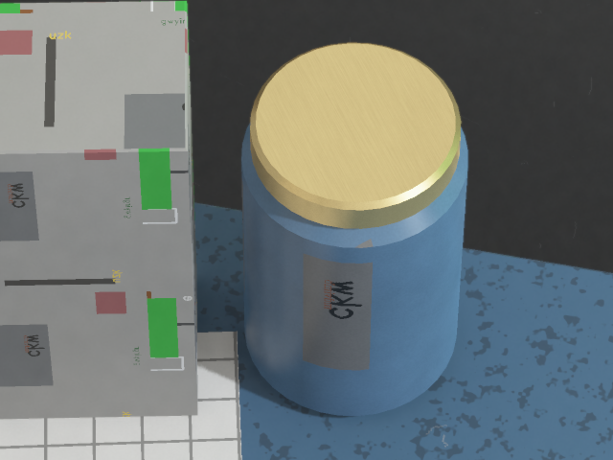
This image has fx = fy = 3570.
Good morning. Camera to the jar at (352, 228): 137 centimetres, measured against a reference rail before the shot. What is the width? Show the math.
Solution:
Depth = 137.0 cm (as stated)
Edge pixels: (242, 229), (463, 229)
Size in pixels = 463 - 242 = 221 px
Real size = depth * size in pixels / focal length = 137.0 * 221 / 3570 = 8.5 cm
